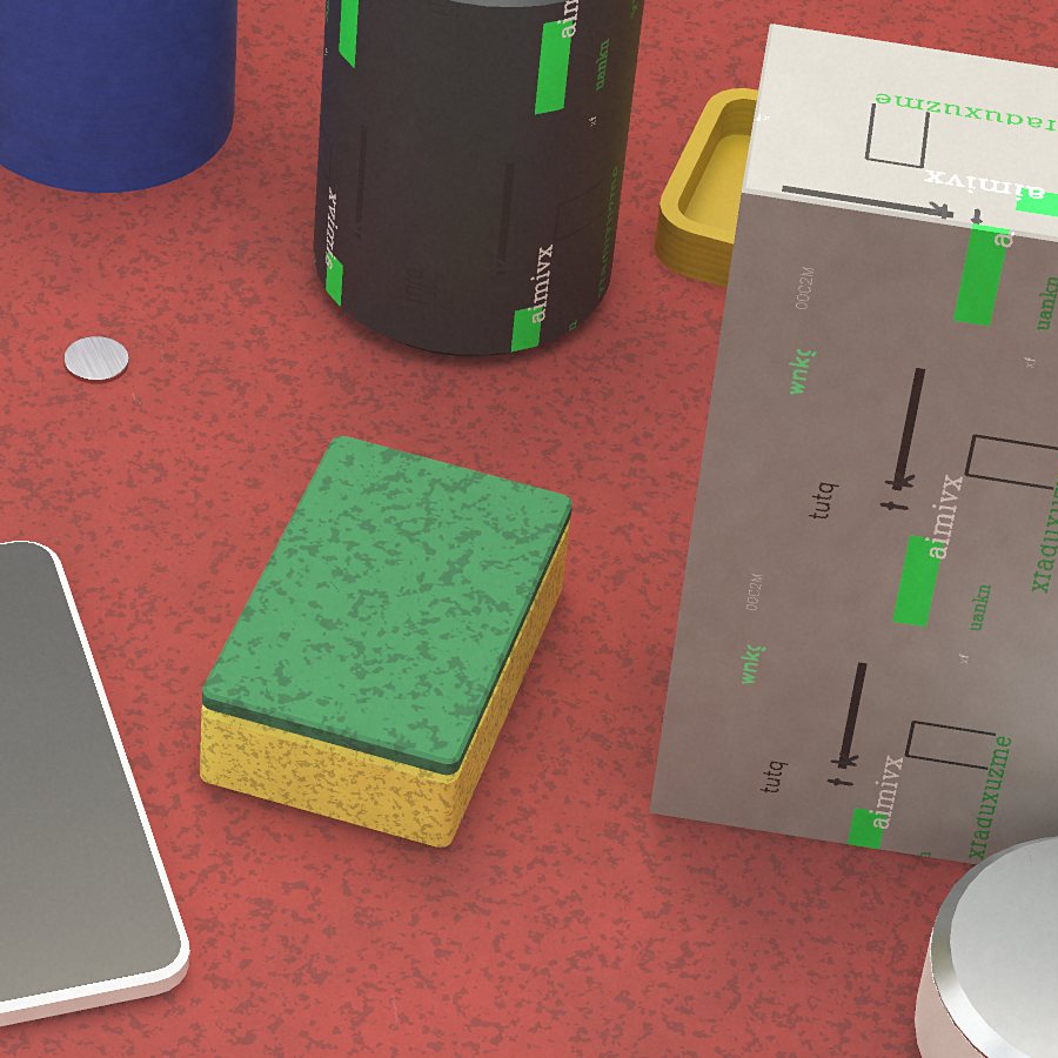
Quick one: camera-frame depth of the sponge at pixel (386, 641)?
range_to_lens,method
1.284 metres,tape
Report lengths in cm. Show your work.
Distance ~ 128.4 cm, as given
Answer: 128.4 cm
